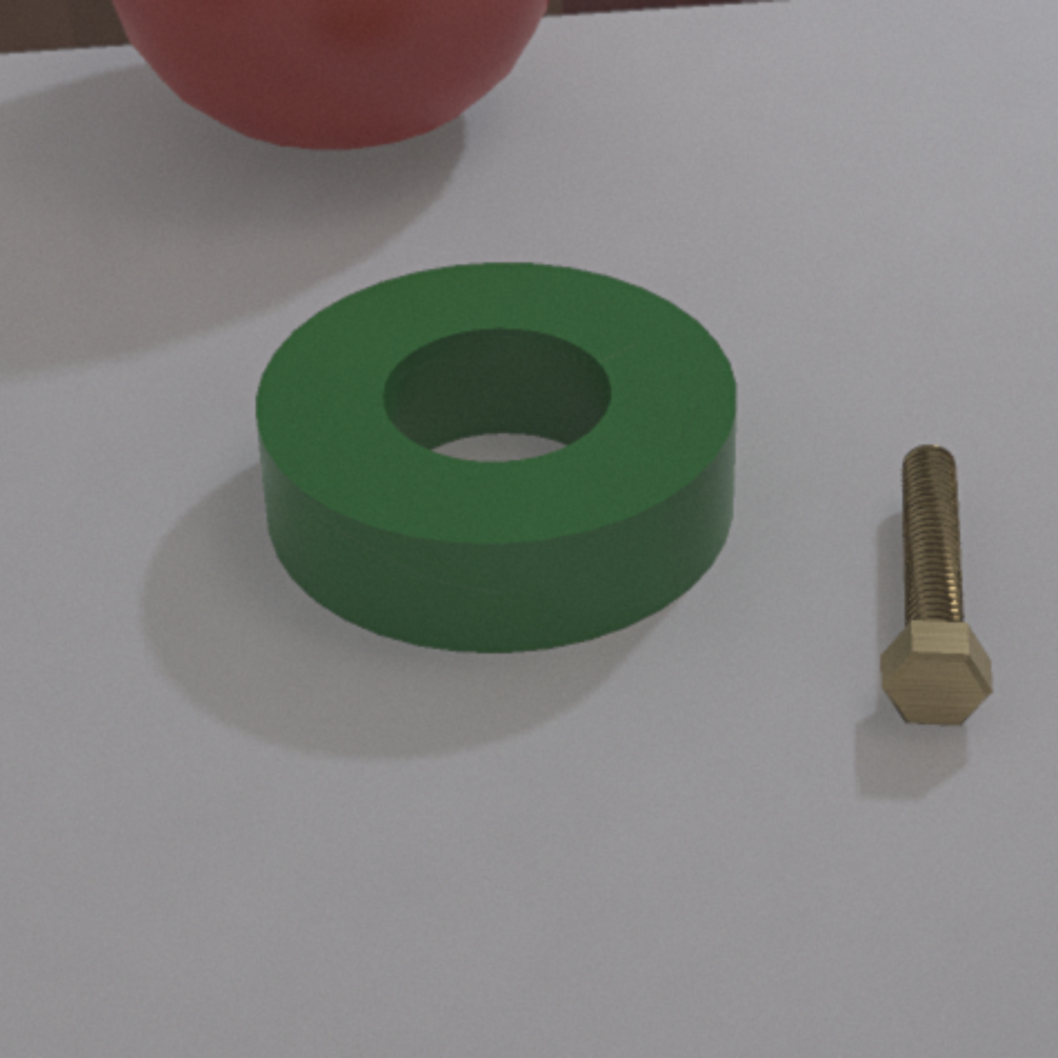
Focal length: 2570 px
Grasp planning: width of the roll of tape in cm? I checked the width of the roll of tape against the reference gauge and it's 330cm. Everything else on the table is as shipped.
Roughly 6.4cm. The 330cm figure must have the wrong number or unit.
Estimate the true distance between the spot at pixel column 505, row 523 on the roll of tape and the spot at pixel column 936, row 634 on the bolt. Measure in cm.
Straight line: 5.8cm.
